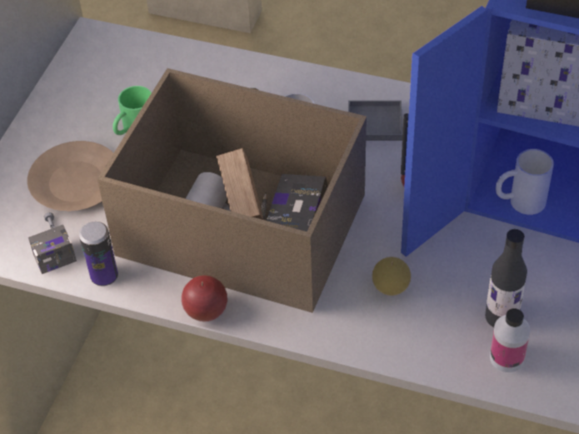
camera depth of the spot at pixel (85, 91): 2.63 m
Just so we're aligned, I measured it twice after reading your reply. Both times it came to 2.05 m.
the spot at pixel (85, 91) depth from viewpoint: 2.05 m
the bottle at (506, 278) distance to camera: 1.63 m
